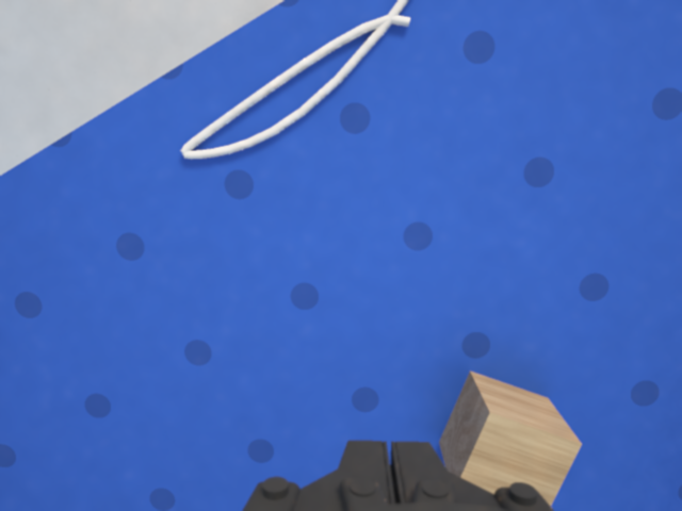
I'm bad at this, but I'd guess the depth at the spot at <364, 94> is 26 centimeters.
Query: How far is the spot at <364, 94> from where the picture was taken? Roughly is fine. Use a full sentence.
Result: The distance between the lens and the spot at <364, 94> is 20 centimeters.
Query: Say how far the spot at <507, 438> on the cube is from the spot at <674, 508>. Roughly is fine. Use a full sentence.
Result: A straight line from the spot at <507, 438> on the cube to the spot at <674, 508> would be 11 centimeters long.
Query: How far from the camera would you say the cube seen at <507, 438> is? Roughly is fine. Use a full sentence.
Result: The distance from the camera to the cube seen at <507, 438> is 19 centimeters.
